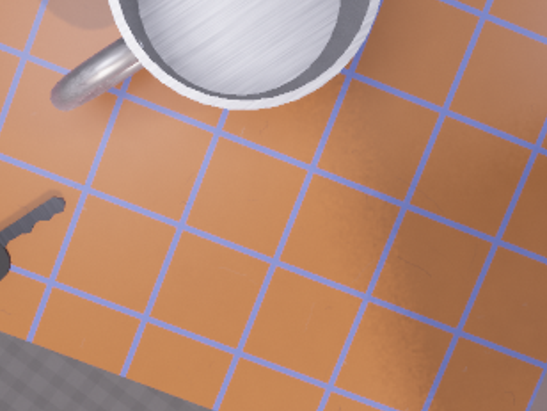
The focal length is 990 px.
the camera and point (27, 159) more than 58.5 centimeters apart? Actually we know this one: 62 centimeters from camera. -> Yes.
